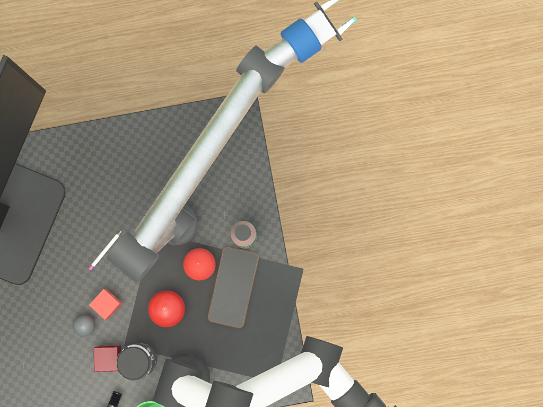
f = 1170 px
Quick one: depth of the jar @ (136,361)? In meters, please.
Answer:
around 2.15 metres
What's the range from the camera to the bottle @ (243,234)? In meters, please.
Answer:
around 2.16 metres
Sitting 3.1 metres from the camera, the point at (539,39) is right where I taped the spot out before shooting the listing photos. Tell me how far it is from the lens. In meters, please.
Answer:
3.1 metres
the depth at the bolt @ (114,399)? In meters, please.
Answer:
around 2.24 metres
